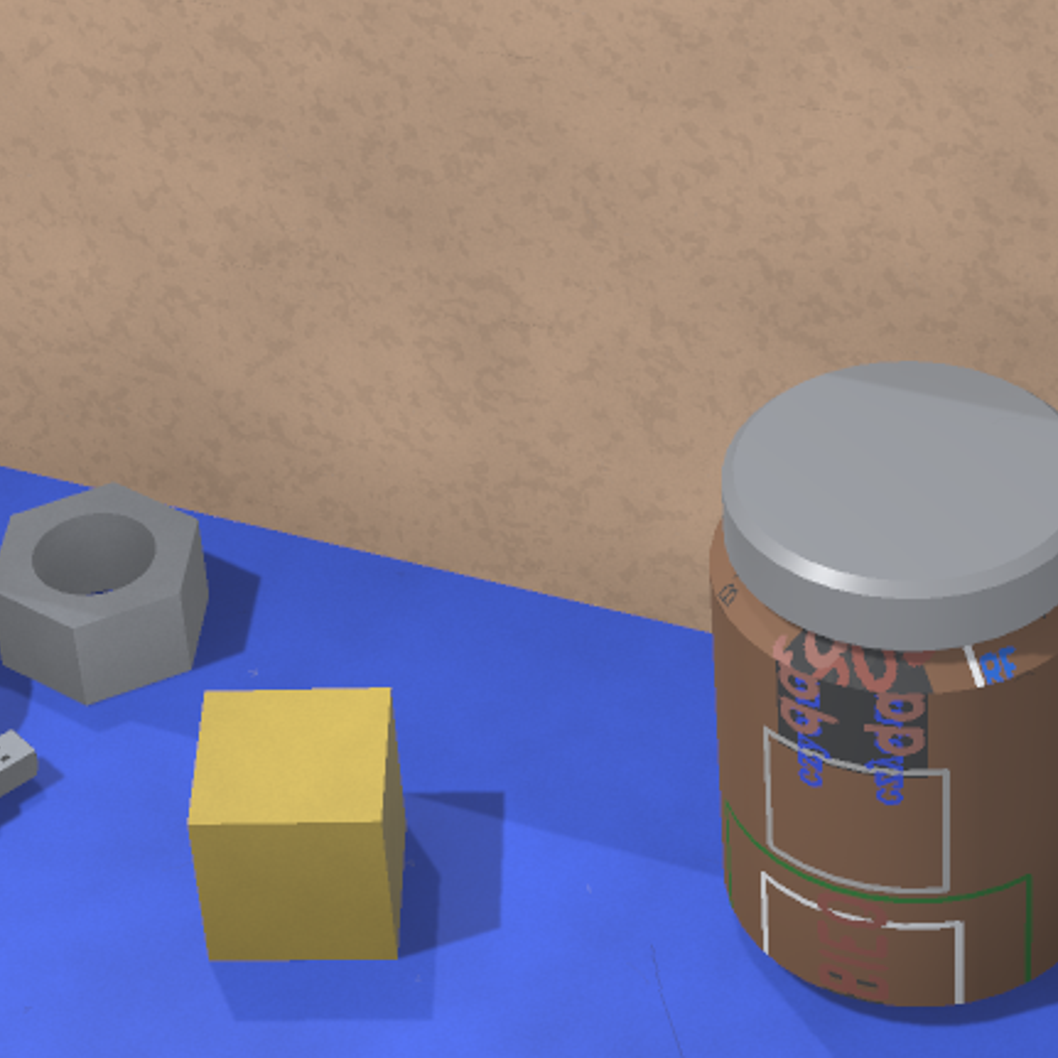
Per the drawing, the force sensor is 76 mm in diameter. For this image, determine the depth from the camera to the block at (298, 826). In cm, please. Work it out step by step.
Actual size ≈ 4.0 cm
Opposite edges: (187, 826), (403, 823)
Apparent size = √((403 - 187)² + (826 - 823)²) = 216 px
Focal length ≈ 3820 px
Distance from the camera = focal length × actual size / apparent size = 3820 × 4.0 / 216 = 70.7 cm
